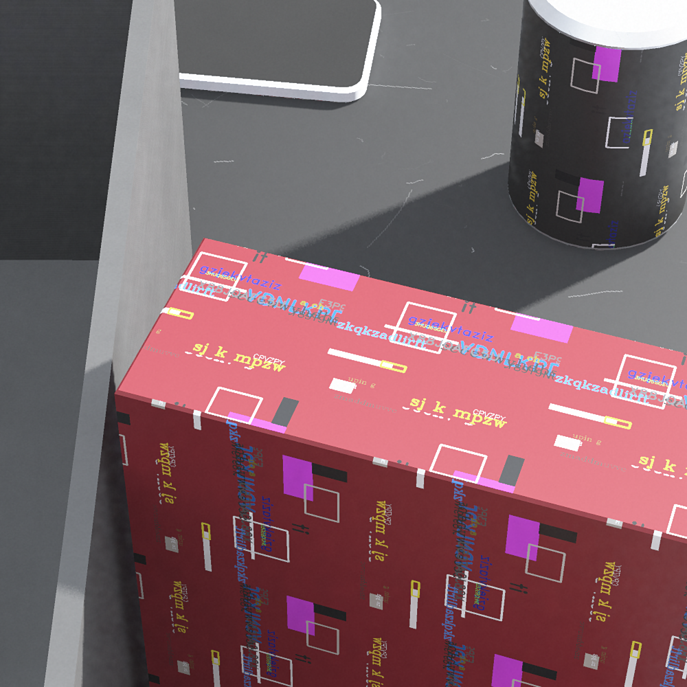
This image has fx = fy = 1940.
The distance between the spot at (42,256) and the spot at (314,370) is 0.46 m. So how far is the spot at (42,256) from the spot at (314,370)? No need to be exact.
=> 0.46 m
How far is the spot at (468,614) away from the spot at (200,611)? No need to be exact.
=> approximately 0.11 m
